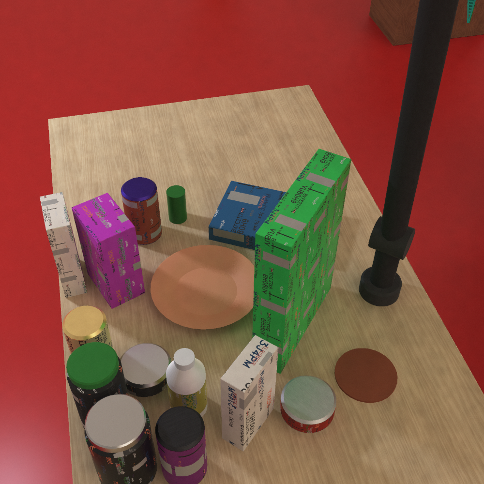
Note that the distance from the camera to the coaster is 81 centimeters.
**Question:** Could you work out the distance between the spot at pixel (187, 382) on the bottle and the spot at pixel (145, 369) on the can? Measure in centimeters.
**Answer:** Approx. 9.1 cm.

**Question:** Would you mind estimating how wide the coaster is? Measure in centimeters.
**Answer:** Approx. 7.6 cm.

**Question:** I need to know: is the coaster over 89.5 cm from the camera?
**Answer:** No.

